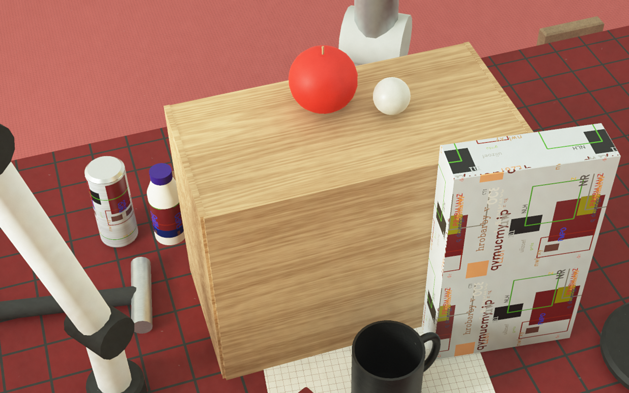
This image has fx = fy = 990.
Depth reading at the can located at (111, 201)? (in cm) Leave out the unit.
132.2
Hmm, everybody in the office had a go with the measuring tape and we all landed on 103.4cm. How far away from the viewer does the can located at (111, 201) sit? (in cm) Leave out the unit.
103.4
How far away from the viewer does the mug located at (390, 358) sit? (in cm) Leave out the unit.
94.5
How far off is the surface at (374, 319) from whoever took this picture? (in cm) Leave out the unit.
97.2
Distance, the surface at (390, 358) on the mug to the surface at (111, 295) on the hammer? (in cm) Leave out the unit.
29.6
